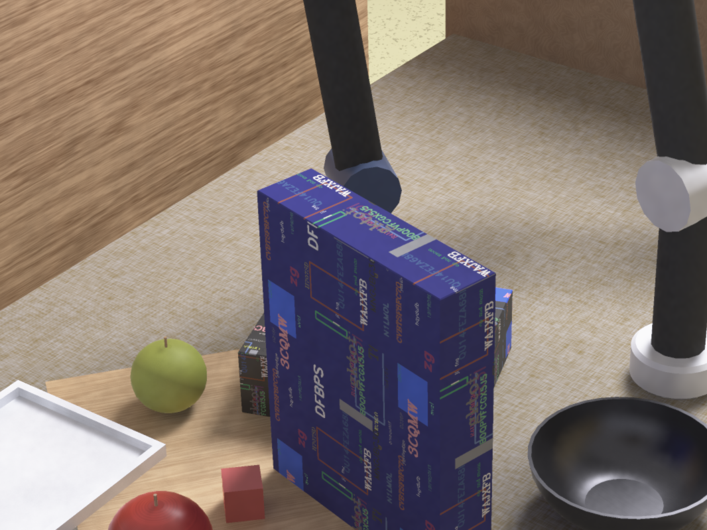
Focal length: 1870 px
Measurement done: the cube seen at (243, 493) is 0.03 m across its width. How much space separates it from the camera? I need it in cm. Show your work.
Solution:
Physical size: about 3.0 cm (as stated)
Opposite edges: (222, 495), (263, 491)
Size in the image = sqrt((263 - 222)^2 + (495 - 491)^2) = 41 px
Distance from the camera = focal length * physical size / size in the image = 1870 * 3.0 / 41 = 136.8 cm
